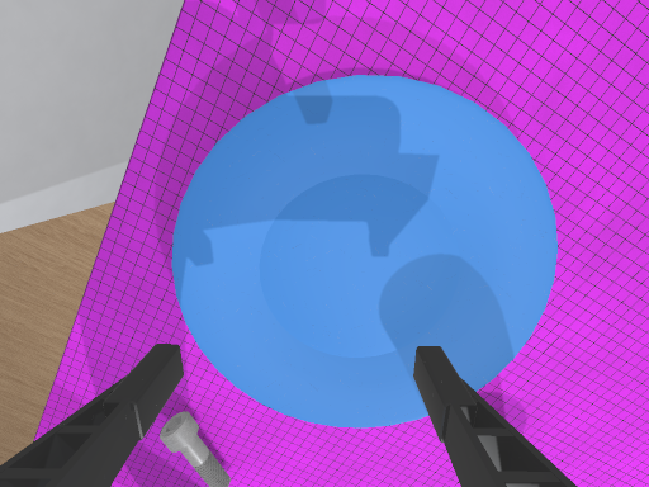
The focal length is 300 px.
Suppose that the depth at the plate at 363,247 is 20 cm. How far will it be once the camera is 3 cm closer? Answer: 17 cm.
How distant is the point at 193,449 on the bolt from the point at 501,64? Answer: Around 35 cm.
